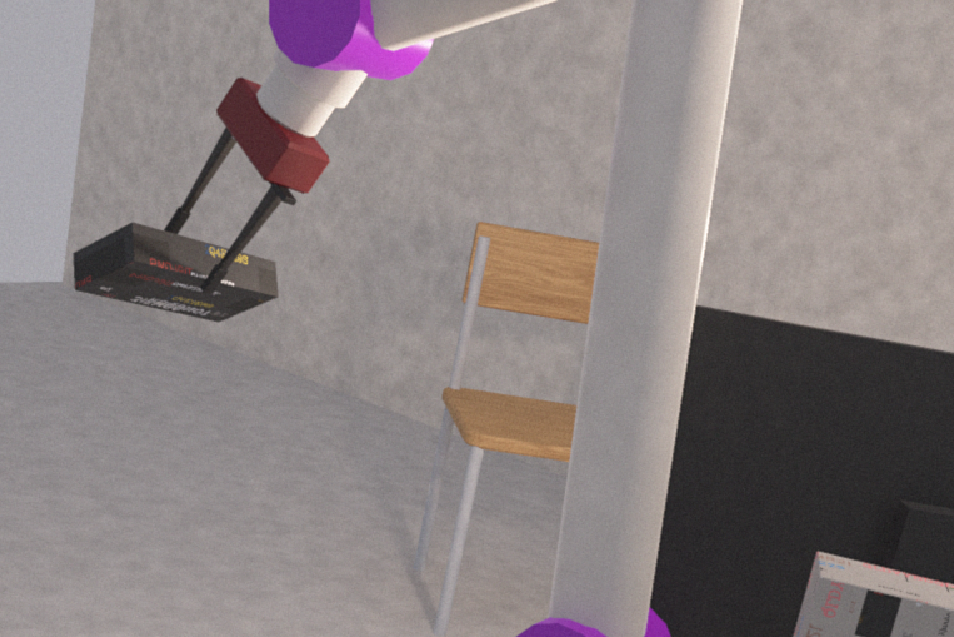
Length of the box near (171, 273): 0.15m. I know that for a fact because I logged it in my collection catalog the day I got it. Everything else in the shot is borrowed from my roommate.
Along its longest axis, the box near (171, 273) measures 0.15m.
